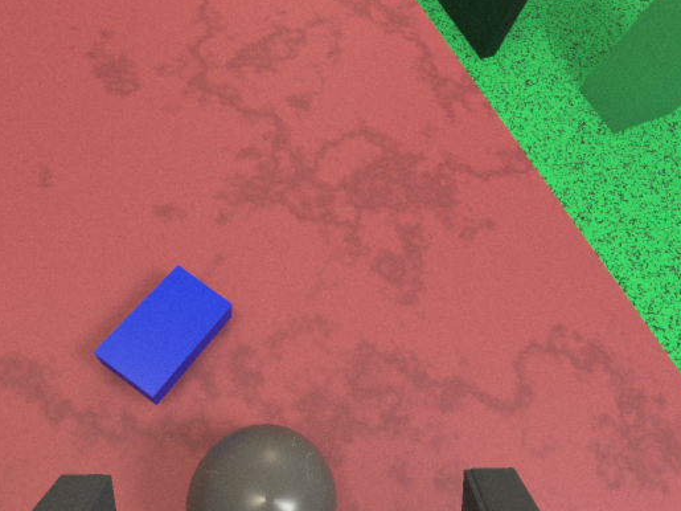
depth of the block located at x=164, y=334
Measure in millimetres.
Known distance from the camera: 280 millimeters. 280 millimeters.
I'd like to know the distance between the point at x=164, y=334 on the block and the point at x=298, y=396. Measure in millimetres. 83 millimeters.
